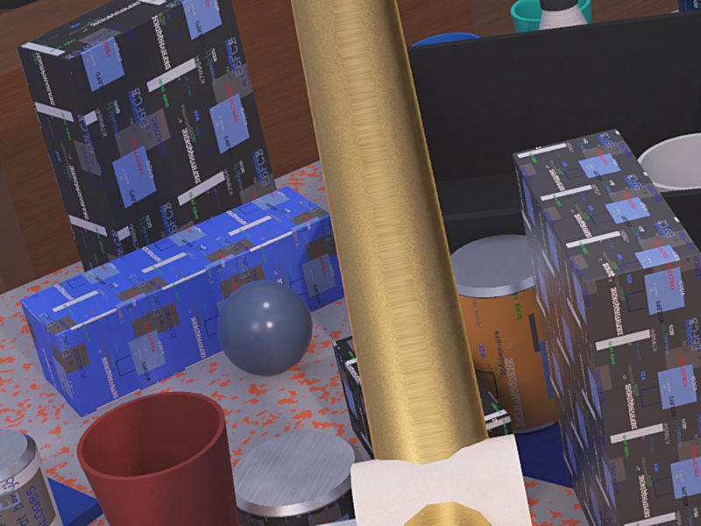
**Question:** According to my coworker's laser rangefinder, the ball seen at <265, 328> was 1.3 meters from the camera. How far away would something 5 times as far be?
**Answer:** That would be 6.5 meters.

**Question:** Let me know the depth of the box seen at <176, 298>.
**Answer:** Depth: 1.348 meters.

